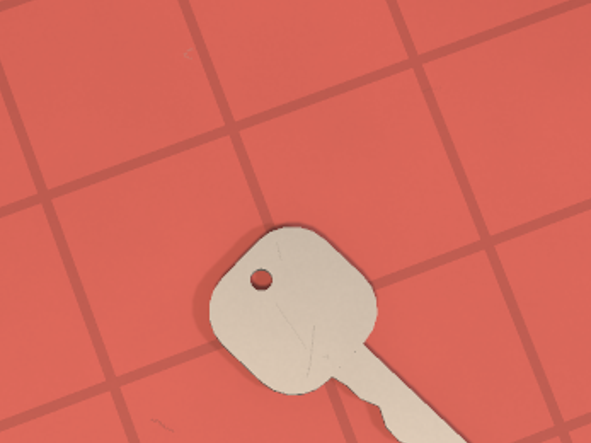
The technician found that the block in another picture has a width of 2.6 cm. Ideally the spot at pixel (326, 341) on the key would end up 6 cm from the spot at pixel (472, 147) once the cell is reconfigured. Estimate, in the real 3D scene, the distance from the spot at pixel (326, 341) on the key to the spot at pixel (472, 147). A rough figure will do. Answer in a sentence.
The distance is about 5 cm.
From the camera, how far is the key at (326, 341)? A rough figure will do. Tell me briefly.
35 cm or so.
